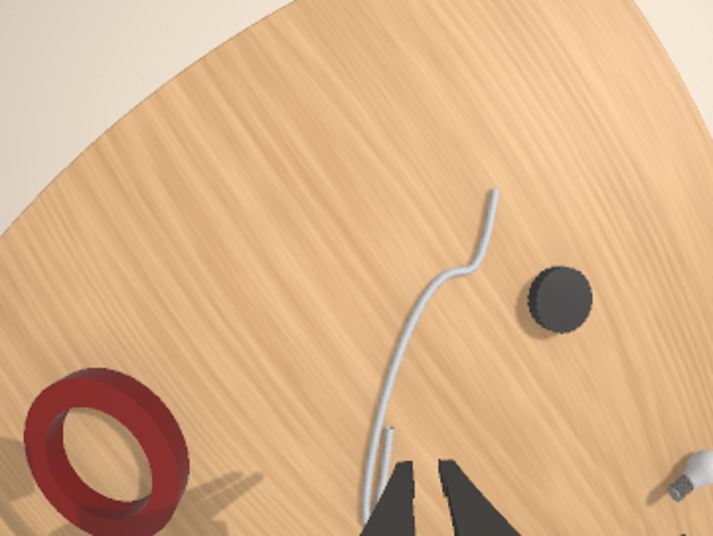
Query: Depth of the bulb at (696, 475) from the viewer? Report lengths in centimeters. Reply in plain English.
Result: Approximately 25.8 centimeters.
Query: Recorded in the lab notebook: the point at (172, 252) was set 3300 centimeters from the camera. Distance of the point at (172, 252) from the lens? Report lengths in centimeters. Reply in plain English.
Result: 3300 centimeters can't be right. It looks like about 24.6 centimeters.
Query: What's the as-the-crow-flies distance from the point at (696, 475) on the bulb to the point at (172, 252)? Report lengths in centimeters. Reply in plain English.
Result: I get 40.6 centimeters.
